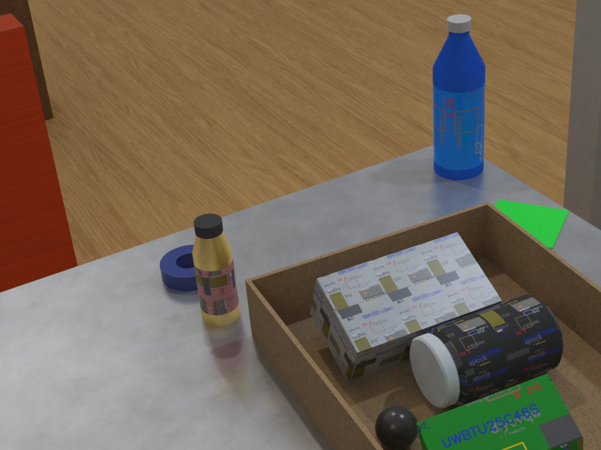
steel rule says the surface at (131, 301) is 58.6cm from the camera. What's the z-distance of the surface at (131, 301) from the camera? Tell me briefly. 58.6cm.
